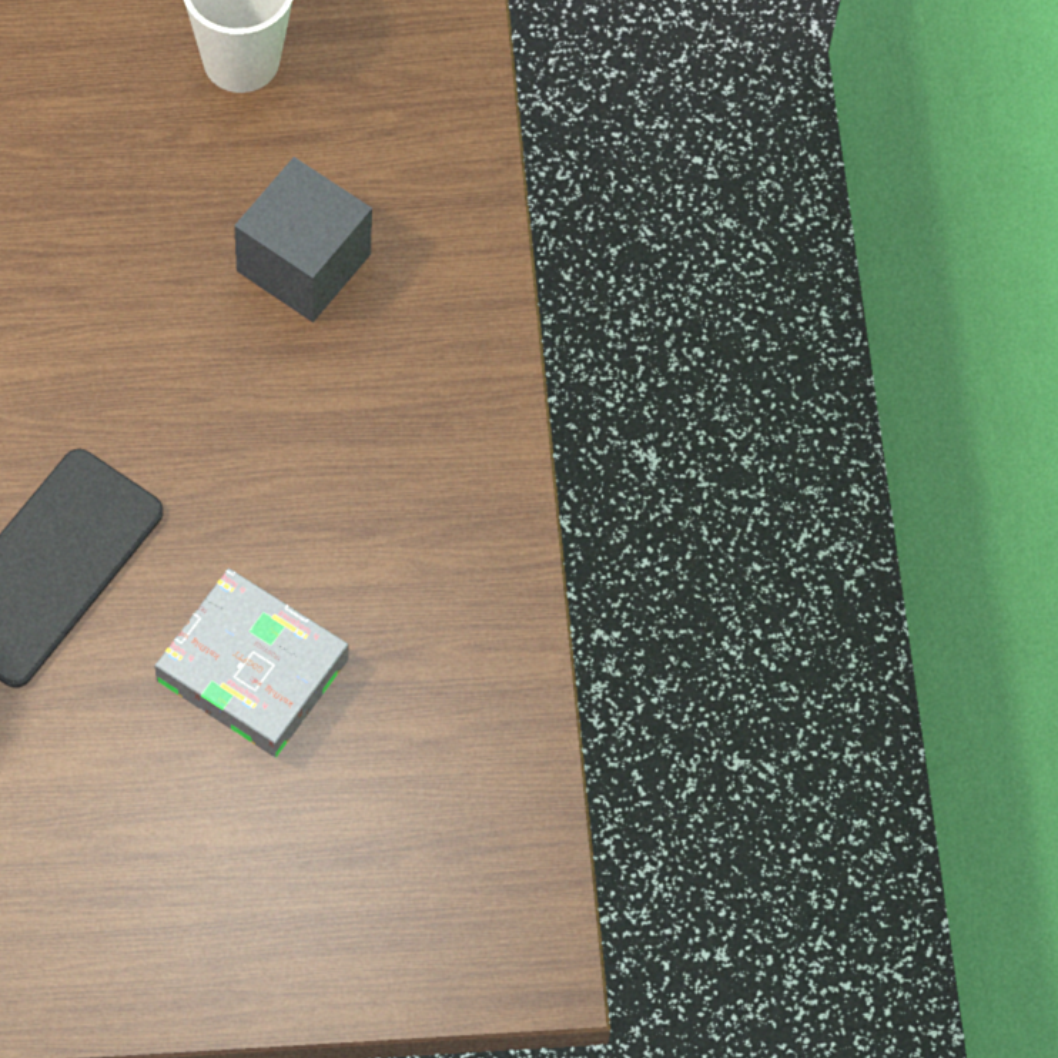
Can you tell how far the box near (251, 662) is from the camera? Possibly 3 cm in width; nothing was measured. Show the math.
Actual span ≈ 8.7 cm
Edge pixels: (188, 621), (315, 703)
Span in pixels = √((315 - 188)² + (703 - 621)²) = 151 px
Focal length ≈ 3810 px
Depth = focal length × actual span / span in pixels = 3810 × 8.7 / 151 = 219.5 cm
